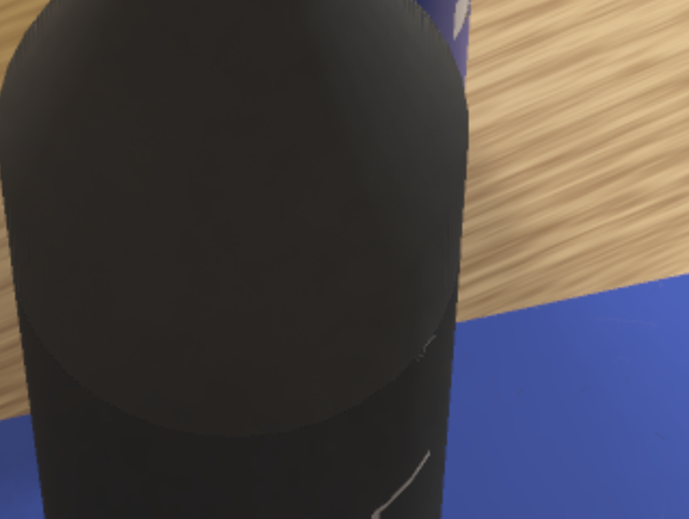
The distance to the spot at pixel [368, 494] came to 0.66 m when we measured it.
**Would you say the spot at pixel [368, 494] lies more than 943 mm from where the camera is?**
No.

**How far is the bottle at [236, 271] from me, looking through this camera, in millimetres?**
586 mm.

